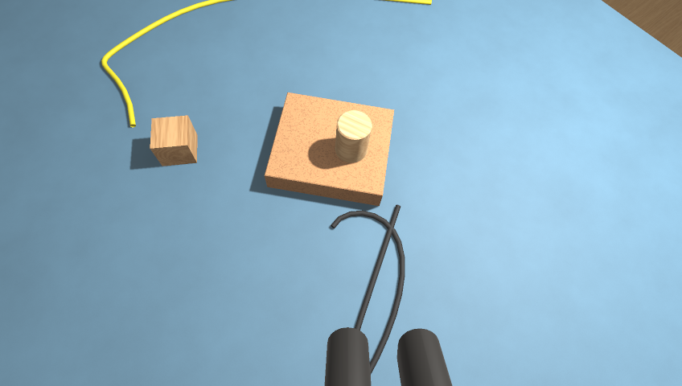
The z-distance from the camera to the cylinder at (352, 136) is 38 cm.
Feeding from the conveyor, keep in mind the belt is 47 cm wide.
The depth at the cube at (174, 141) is 41 cm.
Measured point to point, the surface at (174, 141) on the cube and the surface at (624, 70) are 55 cm apart.
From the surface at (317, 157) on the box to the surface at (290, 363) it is 19 cm.
